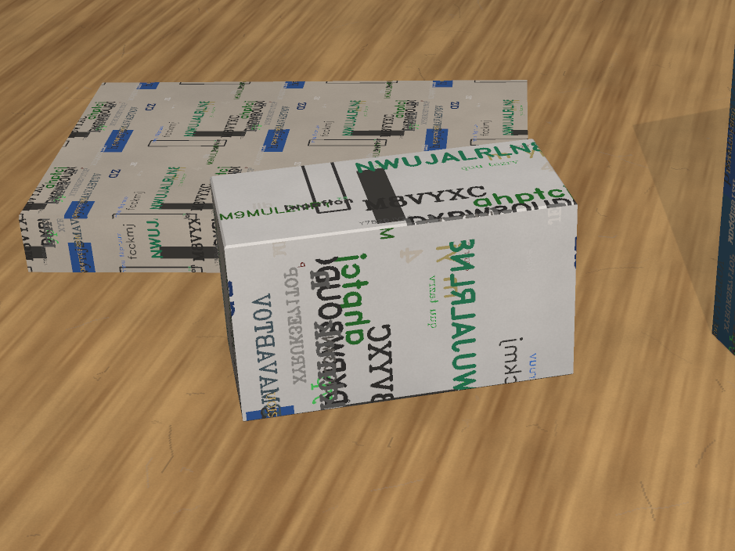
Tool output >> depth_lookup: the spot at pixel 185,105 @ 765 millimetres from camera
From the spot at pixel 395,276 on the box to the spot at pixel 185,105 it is 256 millimetres.
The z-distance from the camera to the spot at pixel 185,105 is 765 millimetres.
